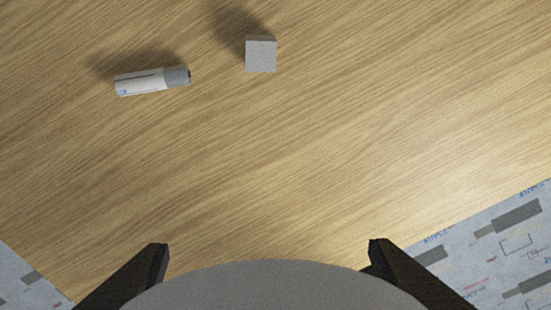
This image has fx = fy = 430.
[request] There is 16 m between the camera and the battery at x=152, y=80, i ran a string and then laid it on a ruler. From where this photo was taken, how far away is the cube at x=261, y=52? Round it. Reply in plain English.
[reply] The camera is 16 inches from the cube at x=261, y=52.
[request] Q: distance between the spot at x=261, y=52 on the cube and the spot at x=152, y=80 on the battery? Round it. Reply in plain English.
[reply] Looks like 4 inches.
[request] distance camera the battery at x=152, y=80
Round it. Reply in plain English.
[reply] 16 m can't be right. It looks like about 16 inches.
